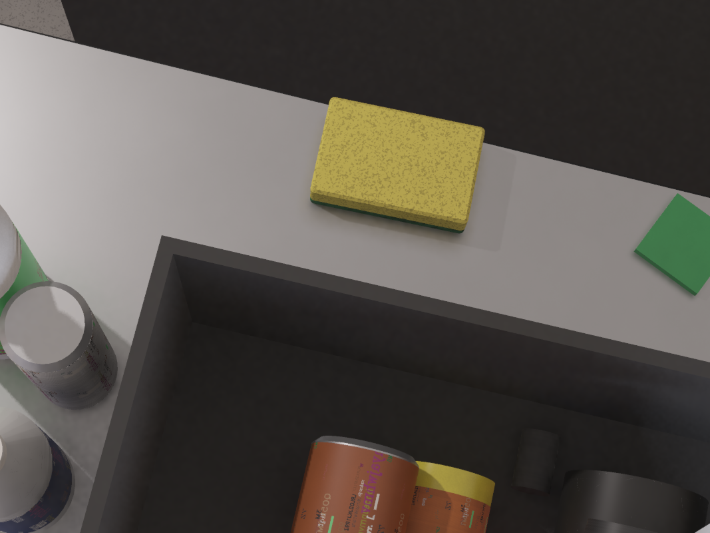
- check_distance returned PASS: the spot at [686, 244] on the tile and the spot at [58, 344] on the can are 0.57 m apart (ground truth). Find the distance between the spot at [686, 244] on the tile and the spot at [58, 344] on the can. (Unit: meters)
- 0.57 m
